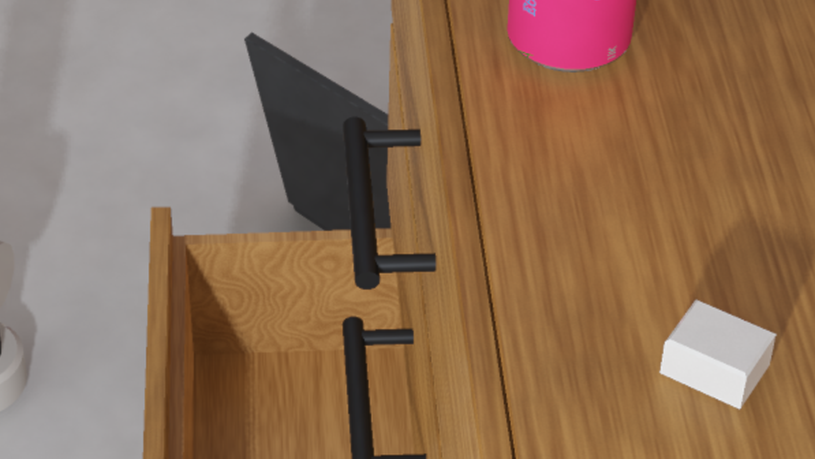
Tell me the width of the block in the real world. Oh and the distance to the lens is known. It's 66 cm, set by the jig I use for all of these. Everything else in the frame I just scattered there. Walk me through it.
Depth = 66.0 cm (your figure)
Edges: (672, 332), (762, 373)
Size in the image = sqrt((762 - 672)^2 + (373 - 332)^2) = 99 px
Focal length: about 1970 px
Real size = depth * size in the image / focal length = 66.0 * 99 / 1970 = 3.3 cm
